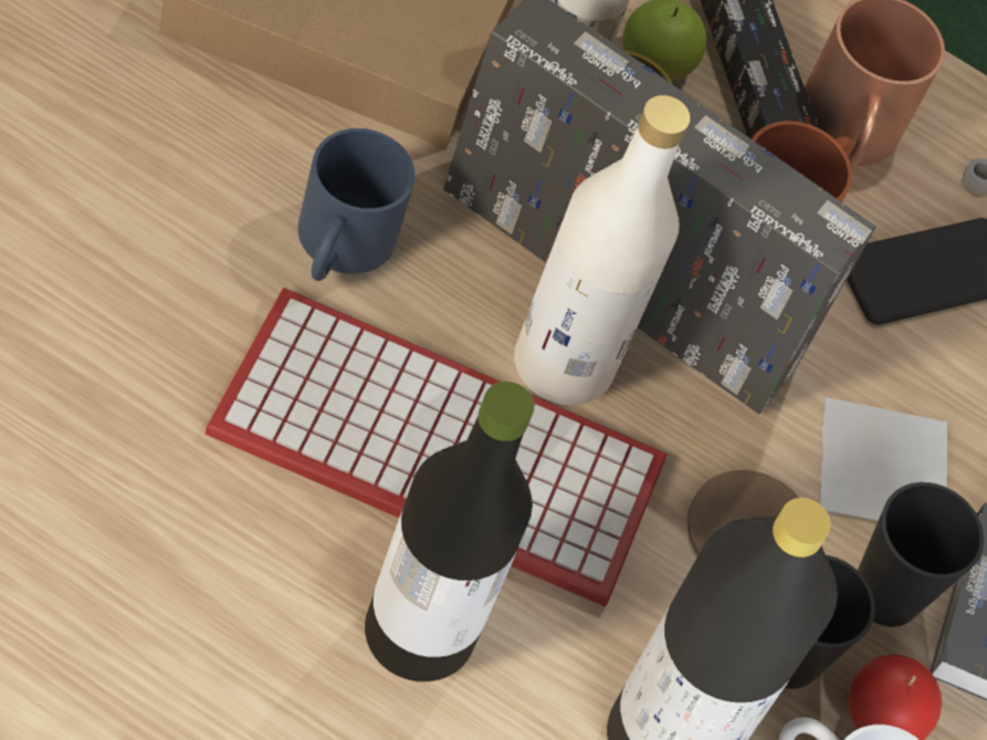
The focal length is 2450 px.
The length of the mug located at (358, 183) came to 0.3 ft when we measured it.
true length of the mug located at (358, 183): 0.3 ft
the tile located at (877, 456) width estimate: 0.3 ft
